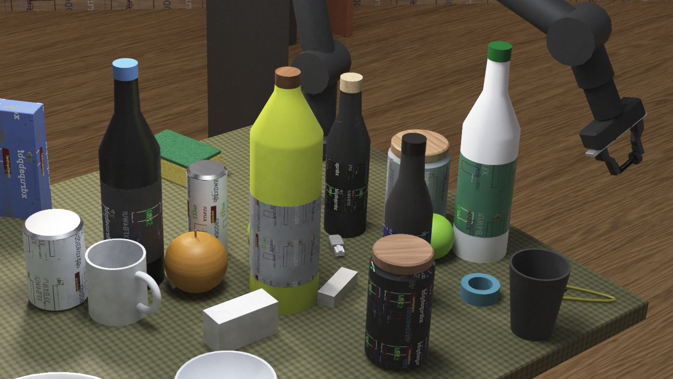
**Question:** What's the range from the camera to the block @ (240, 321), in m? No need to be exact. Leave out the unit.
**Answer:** 1.5

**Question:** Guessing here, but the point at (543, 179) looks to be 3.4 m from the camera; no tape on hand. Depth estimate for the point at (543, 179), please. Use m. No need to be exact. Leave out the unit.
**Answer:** 3.7

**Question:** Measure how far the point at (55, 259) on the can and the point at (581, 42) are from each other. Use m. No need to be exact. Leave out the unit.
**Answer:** 0.7

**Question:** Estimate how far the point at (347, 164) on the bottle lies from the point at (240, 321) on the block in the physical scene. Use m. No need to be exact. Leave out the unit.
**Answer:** 0.3

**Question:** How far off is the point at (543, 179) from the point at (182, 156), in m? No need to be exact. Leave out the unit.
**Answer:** 2.1

